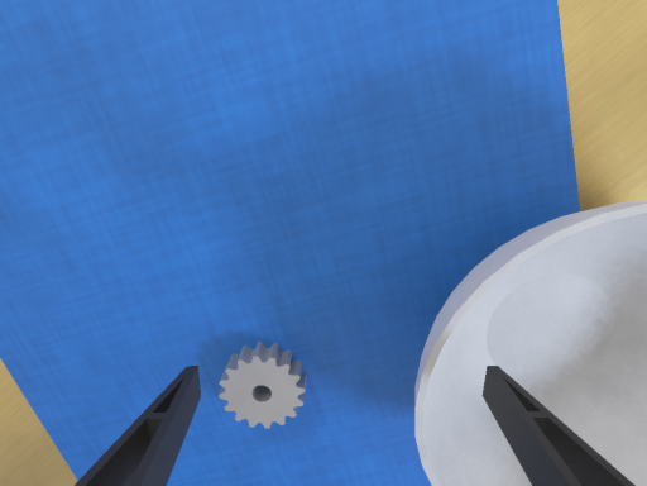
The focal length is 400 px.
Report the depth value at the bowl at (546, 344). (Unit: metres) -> About 0.204 metres.
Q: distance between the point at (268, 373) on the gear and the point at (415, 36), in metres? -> About 0.168 metres.
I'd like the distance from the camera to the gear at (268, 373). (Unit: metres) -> About 0.2 metres.
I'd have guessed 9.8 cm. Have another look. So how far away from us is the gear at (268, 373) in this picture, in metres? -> About 0.2 metres.
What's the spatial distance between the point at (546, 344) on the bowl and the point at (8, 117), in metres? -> About 0.276 metres.
